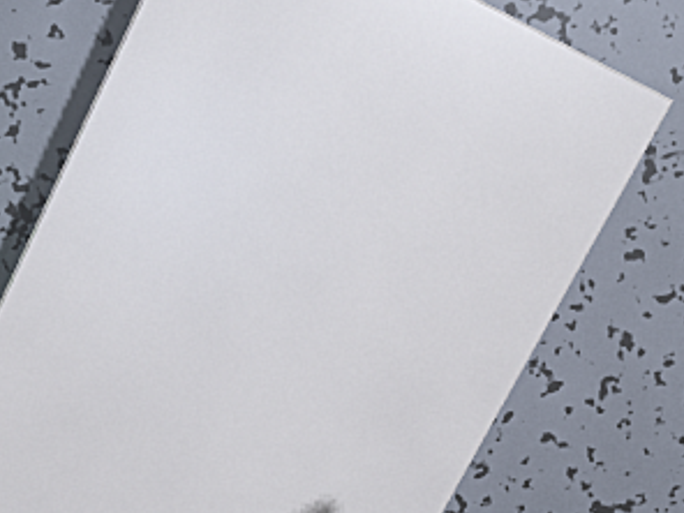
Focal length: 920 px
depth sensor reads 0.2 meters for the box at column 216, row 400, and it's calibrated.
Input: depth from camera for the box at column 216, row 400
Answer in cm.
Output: 20
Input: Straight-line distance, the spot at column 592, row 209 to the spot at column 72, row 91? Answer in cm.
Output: 11.9
